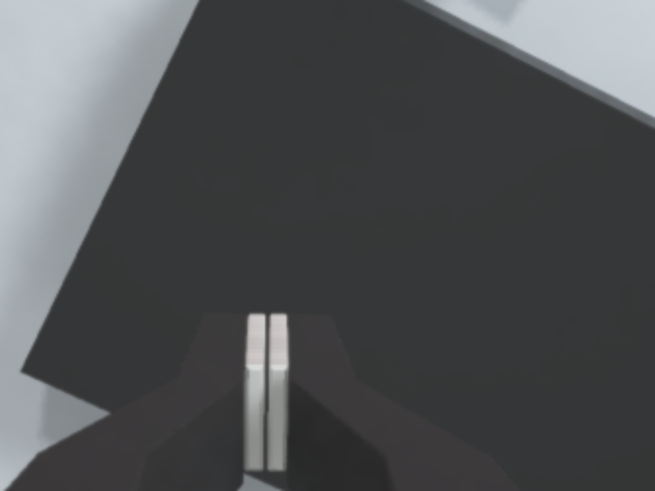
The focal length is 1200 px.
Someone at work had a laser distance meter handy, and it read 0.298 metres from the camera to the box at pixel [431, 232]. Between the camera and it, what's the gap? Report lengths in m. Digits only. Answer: 0.298
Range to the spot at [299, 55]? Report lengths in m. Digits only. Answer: 0.283
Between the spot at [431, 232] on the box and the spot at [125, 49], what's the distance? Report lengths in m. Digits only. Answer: 0.103
